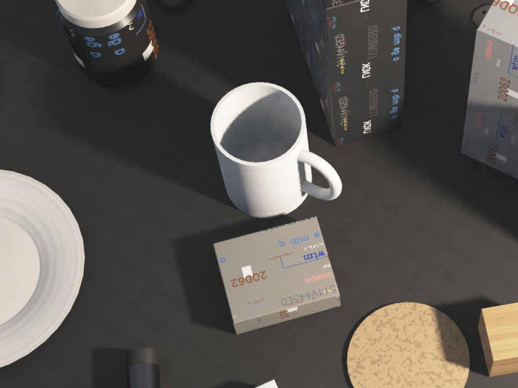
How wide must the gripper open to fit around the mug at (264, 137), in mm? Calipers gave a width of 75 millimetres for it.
75 millimetres

